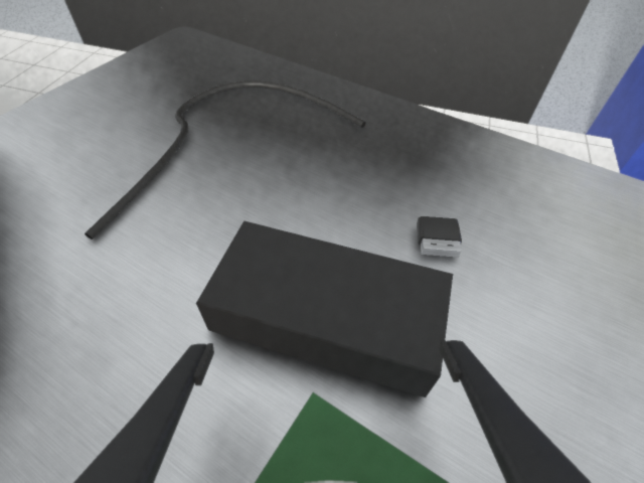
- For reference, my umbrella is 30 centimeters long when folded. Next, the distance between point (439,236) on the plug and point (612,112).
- 164.8 centimeters.
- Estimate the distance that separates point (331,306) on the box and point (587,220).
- 19.8 centimeters.
